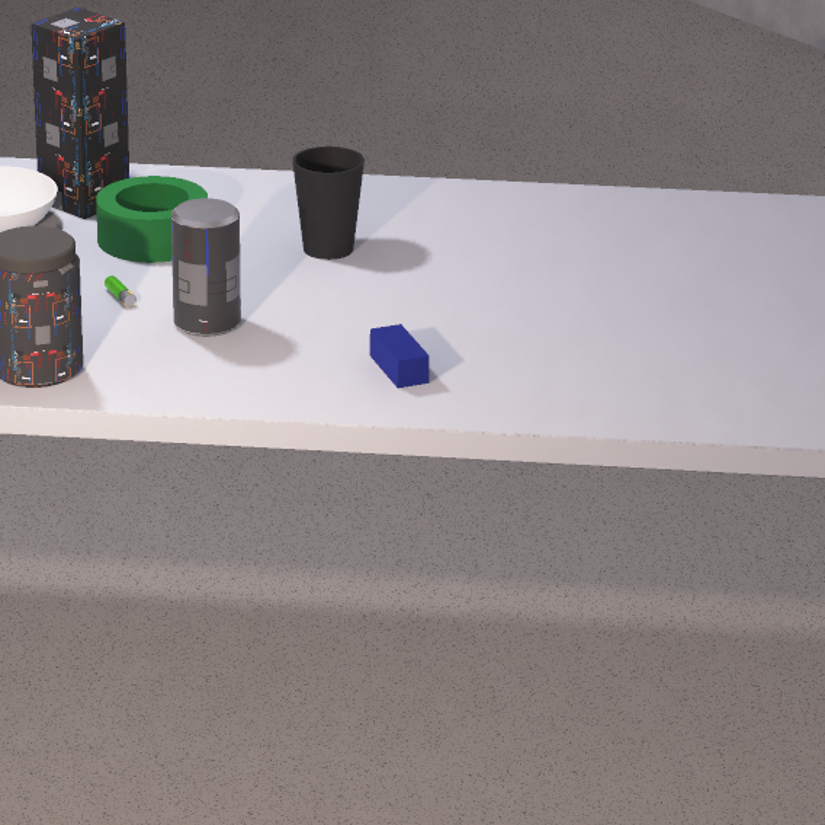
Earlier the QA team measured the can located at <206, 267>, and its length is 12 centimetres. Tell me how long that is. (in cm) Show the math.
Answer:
Real size = 12.0 cm (as stated)
Answer: 12.0 cm
